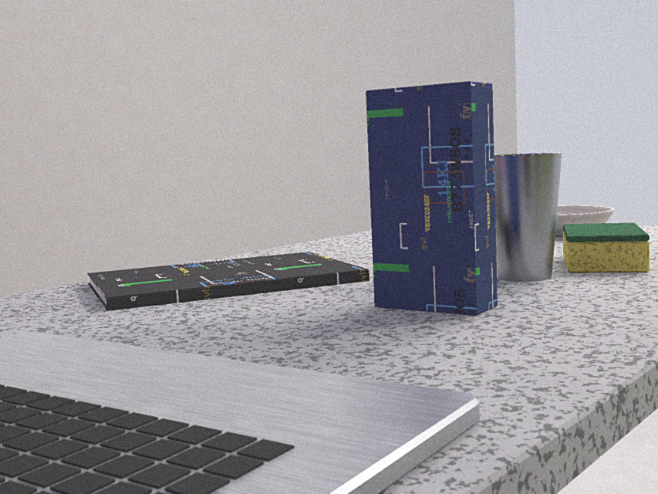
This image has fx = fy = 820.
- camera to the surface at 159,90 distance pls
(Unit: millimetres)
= 4030
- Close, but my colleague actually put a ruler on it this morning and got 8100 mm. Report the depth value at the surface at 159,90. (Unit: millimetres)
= 8100
